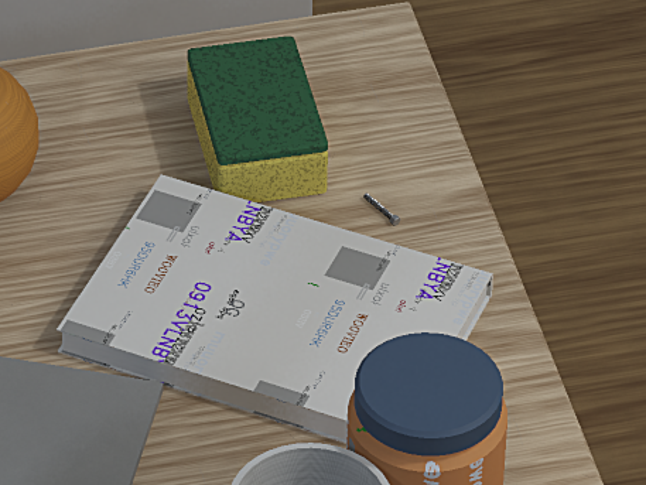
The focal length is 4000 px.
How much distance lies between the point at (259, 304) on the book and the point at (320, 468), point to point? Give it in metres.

0.19

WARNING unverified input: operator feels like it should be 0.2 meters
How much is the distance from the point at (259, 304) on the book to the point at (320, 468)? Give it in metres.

0.19

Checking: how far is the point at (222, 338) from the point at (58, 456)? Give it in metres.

0.1

